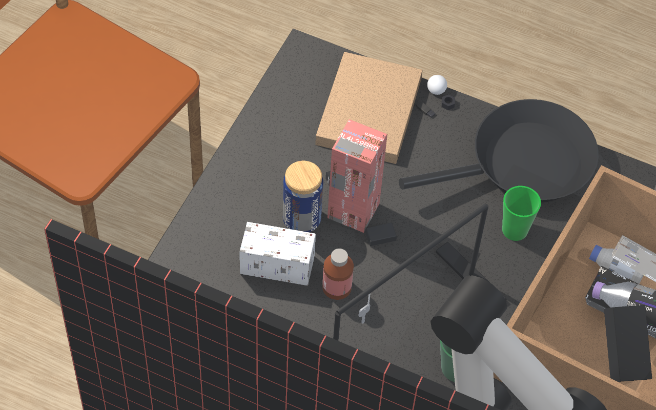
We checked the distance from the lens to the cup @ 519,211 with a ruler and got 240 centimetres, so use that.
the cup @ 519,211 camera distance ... 240 centimetres.
